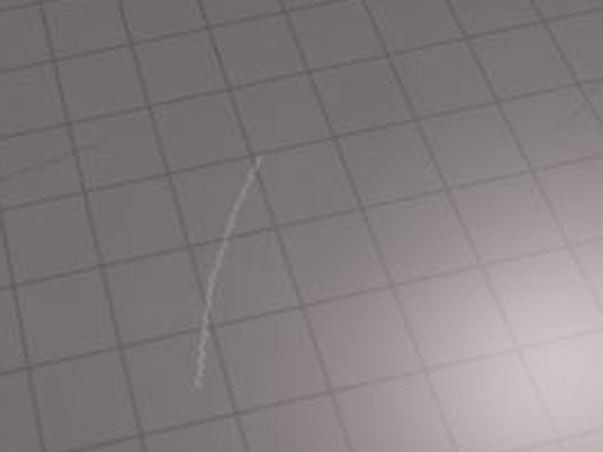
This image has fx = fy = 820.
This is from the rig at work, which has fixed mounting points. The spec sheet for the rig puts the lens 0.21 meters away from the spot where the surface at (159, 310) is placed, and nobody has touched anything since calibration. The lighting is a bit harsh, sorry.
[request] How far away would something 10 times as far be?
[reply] 2.1 meters
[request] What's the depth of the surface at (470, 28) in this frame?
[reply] 0.27 meters
